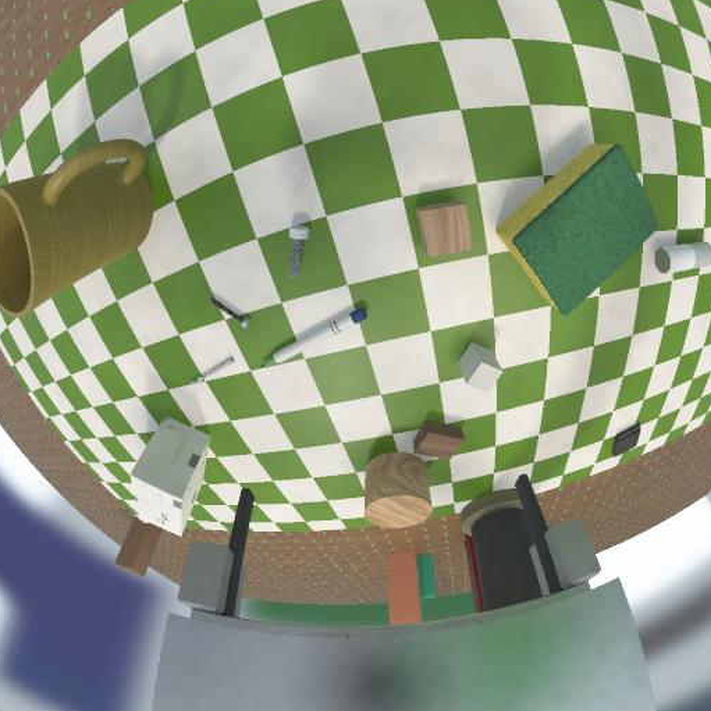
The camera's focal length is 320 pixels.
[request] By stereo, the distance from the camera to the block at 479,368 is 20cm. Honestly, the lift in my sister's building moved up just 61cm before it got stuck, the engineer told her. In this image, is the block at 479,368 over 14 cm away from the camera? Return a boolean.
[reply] True
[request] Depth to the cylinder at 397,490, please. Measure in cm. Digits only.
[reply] 24.8
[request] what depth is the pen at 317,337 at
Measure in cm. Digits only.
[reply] 21.3
